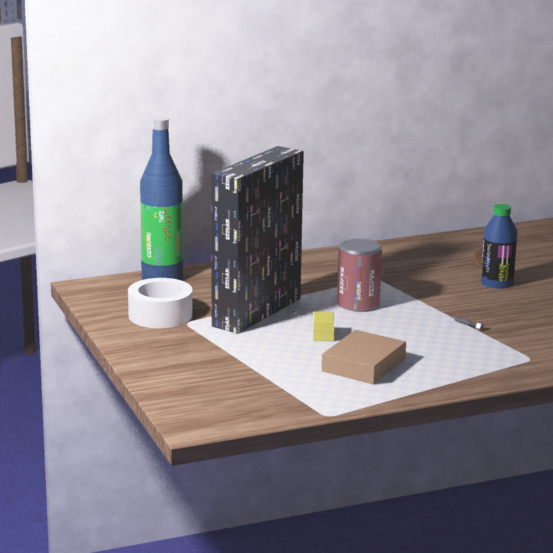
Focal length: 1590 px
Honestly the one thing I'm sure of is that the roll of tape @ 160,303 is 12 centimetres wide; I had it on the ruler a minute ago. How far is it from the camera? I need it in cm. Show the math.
Actual size = 12.0 cm (your figure)
Endpoints: (128, 303), (191, 303)
Size in pixels = 191 - 128 = 63 px
Distance from the camera = focal length × actual size / size in pixels = 1590 × 12.0 / 63 = 302.9 cm
